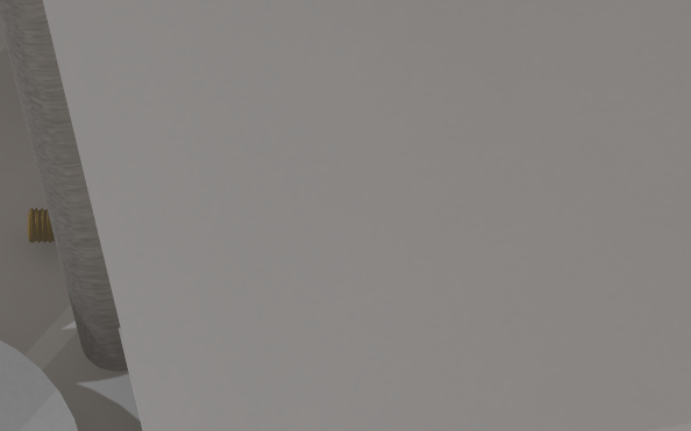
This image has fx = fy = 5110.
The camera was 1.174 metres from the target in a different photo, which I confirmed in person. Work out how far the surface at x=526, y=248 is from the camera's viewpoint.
Around 0.496 metres
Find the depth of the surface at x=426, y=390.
Around 0.489 metres
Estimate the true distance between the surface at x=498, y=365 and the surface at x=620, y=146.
Around 0.027 metres
